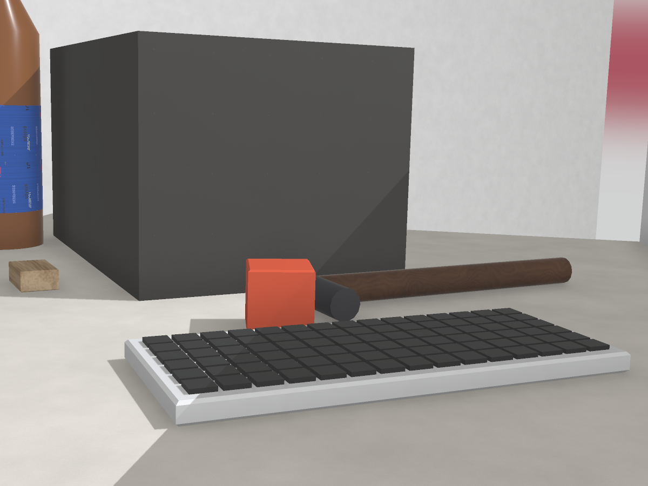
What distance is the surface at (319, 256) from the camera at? Roughly 0.822 m
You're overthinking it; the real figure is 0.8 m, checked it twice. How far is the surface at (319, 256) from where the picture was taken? 0.8 m
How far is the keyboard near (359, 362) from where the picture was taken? Roughly 0.518 m
